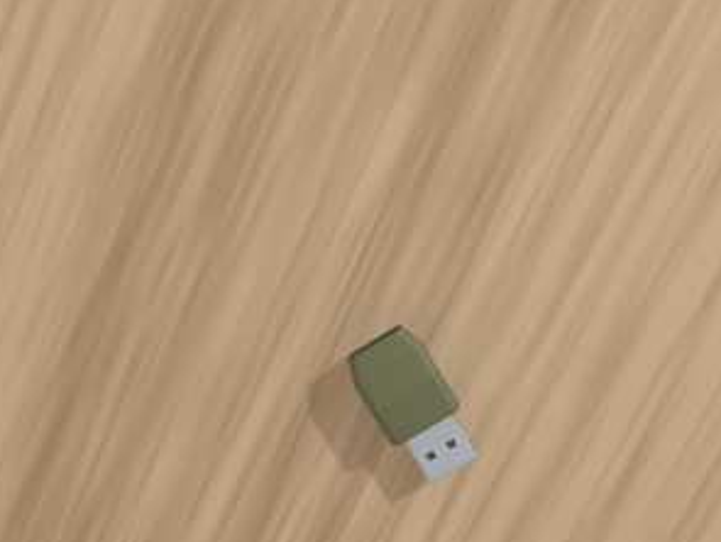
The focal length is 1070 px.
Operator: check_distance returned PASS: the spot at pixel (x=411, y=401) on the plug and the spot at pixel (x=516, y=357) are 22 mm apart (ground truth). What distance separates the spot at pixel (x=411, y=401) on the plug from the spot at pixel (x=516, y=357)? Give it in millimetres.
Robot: 22 mm
